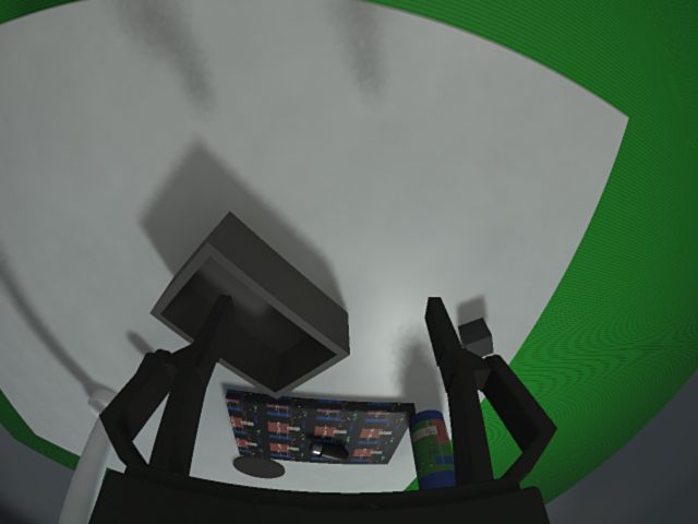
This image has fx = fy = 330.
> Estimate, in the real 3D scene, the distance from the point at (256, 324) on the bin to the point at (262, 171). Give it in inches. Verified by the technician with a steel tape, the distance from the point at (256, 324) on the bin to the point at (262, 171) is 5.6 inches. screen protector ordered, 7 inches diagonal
5.6 inches
